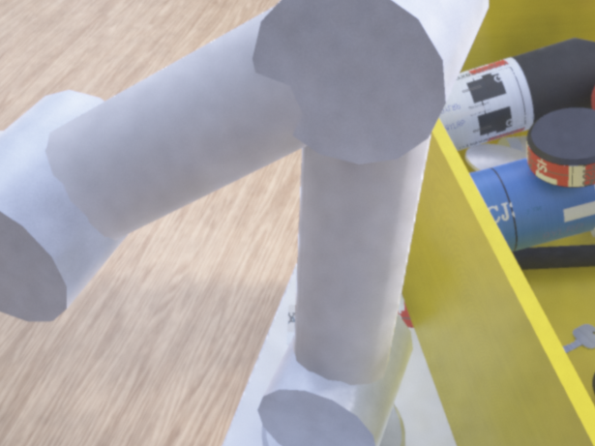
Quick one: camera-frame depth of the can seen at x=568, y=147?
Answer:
67.8 centimetres
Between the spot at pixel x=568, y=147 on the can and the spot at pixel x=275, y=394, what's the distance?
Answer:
35.8 centimetres
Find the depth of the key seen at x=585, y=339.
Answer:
74.9 centimetres
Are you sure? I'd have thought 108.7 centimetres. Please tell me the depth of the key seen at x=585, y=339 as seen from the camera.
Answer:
74.9 centimetres
